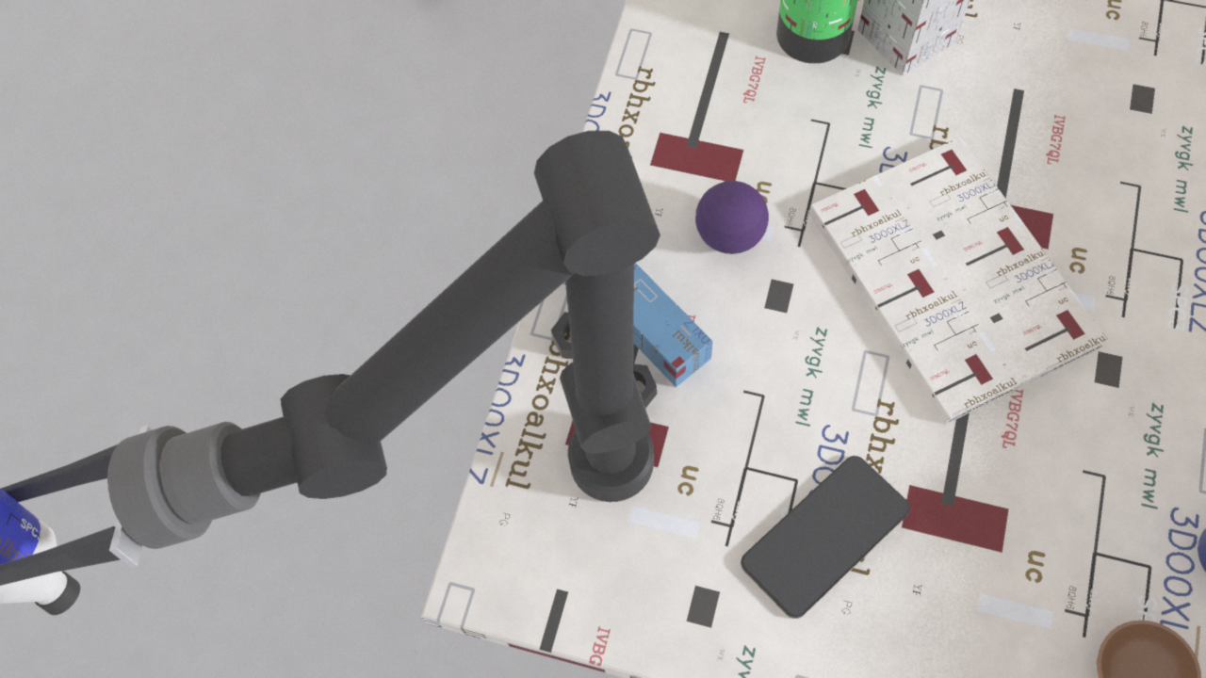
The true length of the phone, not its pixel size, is 14.7 cm.
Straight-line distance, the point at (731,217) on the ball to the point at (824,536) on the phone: 29.9 cm.
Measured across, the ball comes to 6.7 cm.
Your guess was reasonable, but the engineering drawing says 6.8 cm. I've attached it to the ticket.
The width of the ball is 6.8 cm.
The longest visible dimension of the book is 25 cm.
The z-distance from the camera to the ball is 119 cm.
